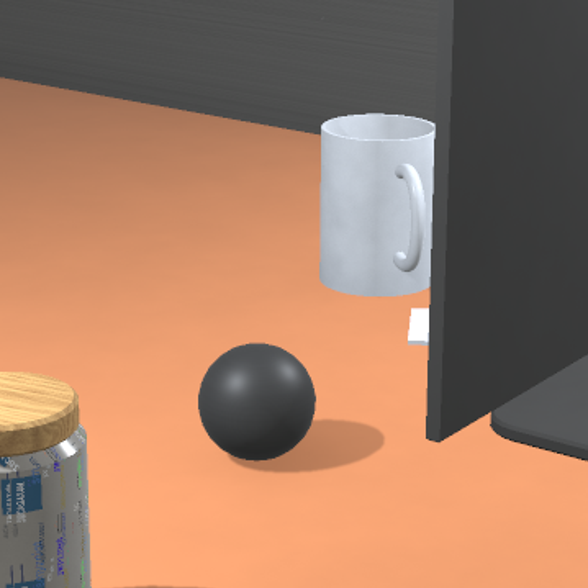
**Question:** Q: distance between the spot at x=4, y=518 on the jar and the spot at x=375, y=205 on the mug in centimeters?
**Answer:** Around 56.6 cm.

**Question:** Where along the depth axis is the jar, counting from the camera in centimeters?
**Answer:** Roughly 82.6 cm.

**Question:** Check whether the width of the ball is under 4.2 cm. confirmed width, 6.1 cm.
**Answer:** No.

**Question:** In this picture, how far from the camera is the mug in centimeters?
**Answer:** 126.3 cm.

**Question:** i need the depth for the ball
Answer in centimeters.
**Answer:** 98.1 cm.

